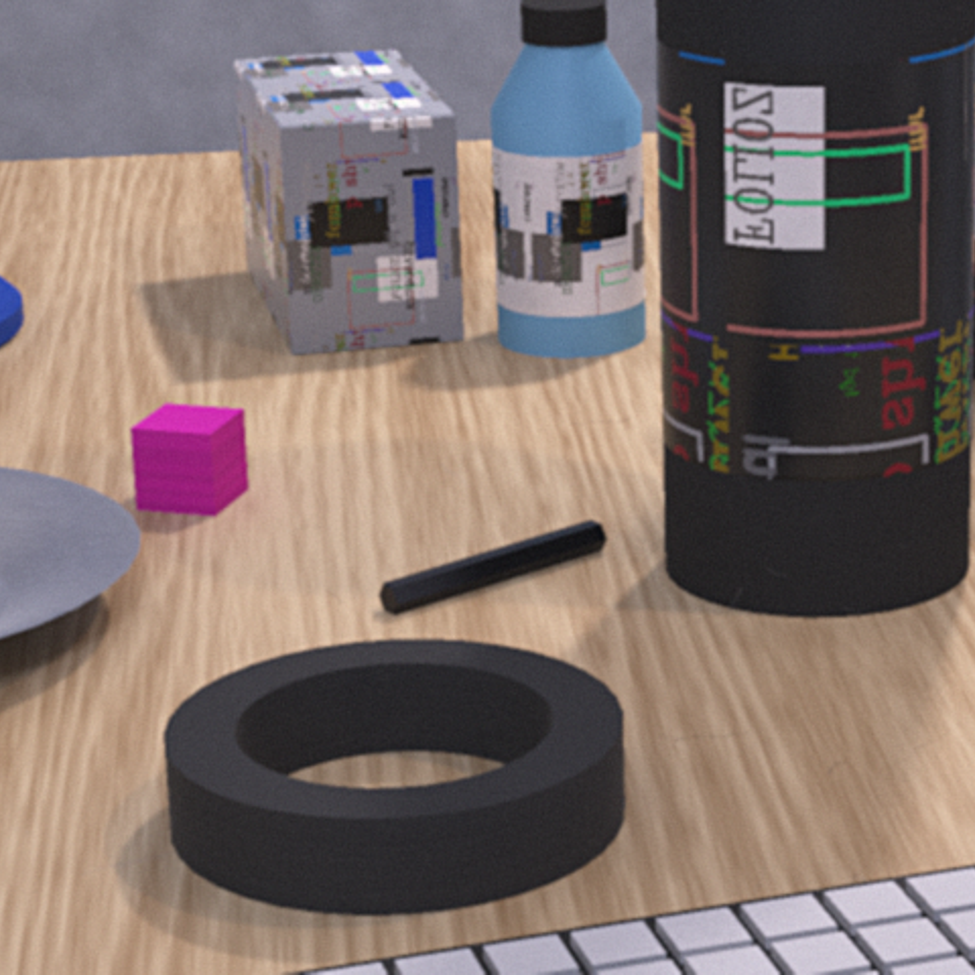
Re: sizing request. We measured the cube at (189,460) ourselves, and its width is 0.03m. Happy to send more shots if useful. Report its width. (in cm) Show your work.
Physical span = 3.0 cm (your figure)
There's nothing to calculate: the width is 3.0 cm.
